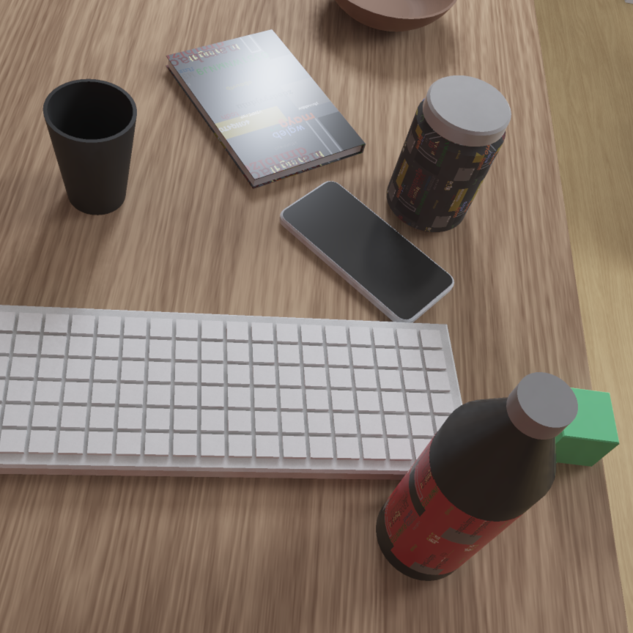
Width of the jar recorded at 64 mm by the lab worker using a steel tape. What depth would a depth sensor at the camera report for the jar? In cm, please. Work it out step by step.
True size ≈ 6.4 cm, as given
Edges: (407, 133), (486, 173)
Size in the image = sqrt((486 - 407)^2 + (173 - 133)^2) = 89 px
Focal length ≈ 770 px
Depth = focal length * true size / size in the image = 770 * 6.4 / 89 = 55.4 cm
